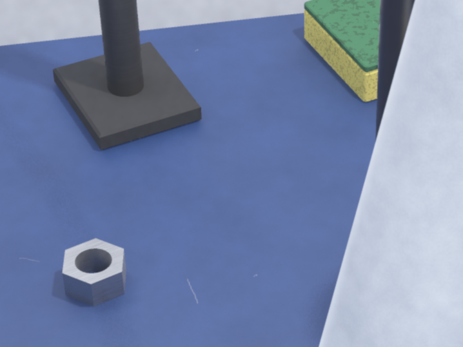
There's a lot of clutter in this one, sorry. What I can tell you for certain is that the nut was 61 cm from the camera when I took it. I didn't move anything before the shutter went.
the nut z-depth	61 cm
